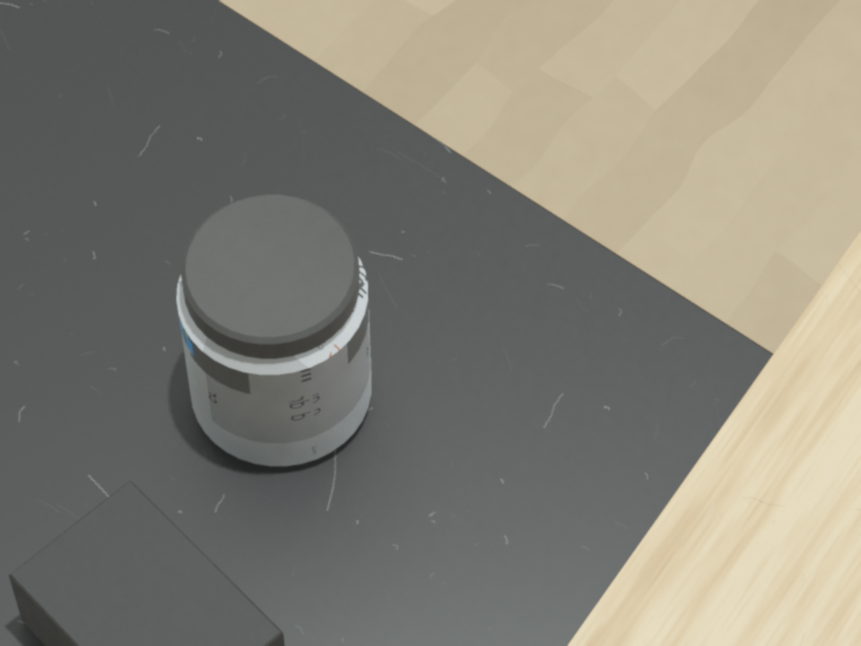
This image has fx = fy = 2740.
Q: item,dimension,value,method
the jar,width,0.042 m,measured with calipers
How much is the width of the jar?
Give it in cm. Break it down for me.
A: Real size = 4.2 cm (as stated)
Answer: 4.2 cm
